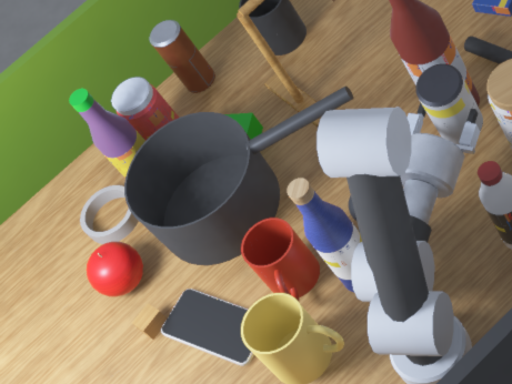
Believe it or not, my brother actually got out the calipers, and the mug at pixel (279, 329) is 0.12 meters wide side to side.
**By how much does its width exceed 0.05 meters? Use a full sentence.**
Going by the figure you gave, it's 0.07 meters.

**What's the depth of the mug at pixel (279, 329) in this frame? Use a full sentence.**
Measured from the camera, the mug at pixel (279, 329) is 2.35 meters away.

